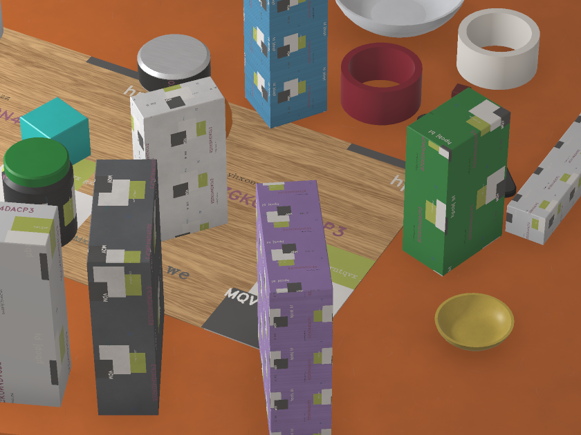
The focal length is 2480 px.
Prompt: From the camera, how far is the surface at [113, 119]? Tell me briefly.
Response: That's 9.3 ft.

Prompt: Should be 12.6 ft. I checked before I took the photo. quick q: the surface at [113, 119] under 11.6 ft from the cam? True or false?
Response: false

